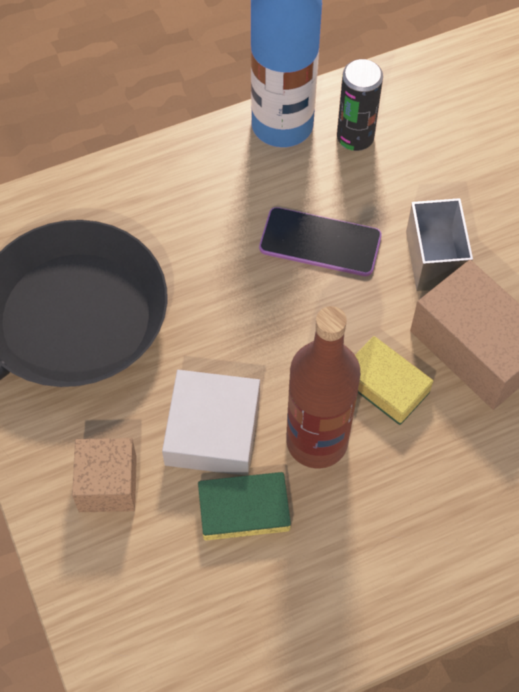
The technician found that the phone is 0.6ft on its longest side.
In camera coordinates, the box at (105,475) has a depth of 5.3ft.
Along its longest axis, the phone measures 0.6ft.
